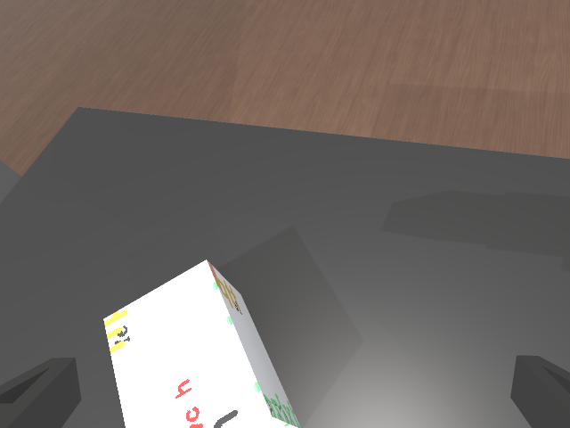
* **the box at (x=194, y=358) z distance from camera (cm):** 15.2
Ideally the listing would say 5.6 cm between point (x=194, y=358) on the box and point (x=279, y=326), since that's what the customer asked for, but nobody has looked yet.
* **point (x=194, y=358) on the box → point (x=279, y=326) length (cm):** 5.2
